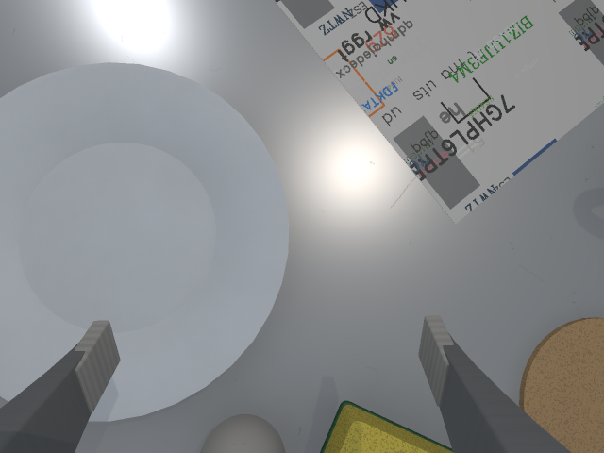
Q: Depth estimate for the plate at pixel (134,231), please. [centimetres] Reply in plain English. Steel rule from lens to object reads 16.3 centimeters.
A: The depth is 16.3 centimeters.
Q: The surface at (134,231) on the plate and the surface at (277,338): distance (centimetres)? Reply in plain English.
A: It comes to 7.3 centimeters.
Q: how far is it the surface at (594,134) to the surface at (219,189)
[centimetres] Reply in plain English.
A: It comes to 17.2 centimeters.
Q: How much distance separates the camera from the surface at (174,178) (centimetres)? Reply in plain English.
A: That's 16.7 centimeters.
